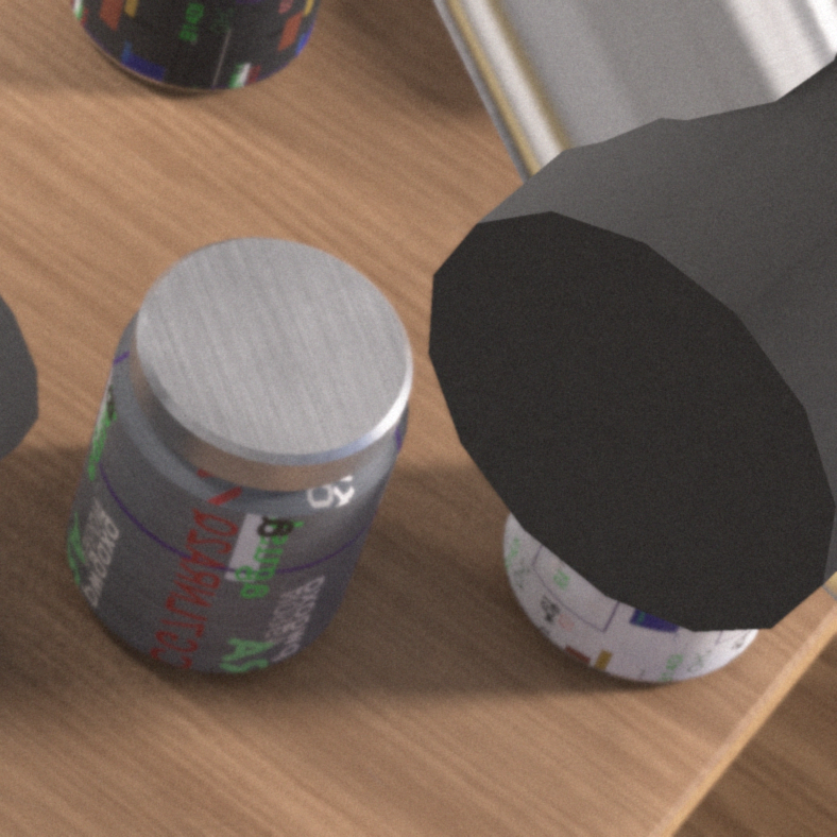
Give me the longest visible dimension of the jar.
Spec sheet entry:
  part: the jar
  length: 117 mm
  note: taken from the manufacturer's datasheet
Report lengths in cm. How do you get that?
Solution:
Actual span = 11.7 cm (from the question)
No estimate is needed, so the answer is 11.7 cm.
